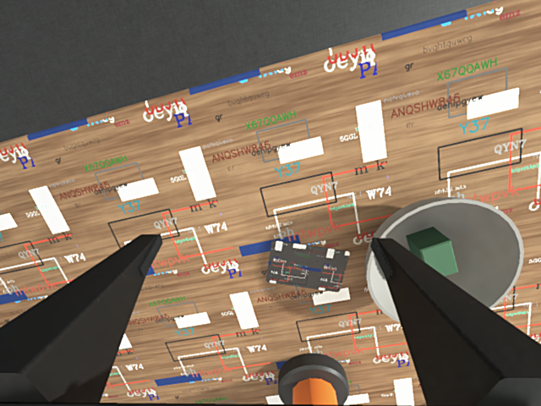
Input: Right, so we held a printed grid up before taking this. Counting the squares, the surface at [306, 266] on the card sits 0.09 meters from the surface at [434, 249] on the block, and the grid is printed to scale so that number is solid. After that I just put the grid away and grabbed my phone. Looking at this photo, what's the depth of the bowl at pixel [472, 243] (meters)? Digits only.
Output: 0.19
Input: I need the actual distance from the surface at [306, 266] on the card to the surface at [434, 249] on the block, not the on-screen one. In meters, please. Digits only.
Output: 0.09
